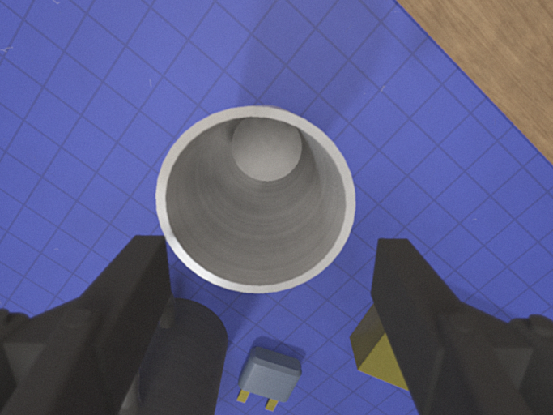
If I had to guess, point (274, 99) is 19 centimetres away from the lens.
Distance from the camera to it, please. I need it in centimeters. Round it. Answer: about 20 centimetres
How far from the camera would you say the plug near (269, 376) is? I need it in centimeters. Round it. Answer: about 25 centimetres
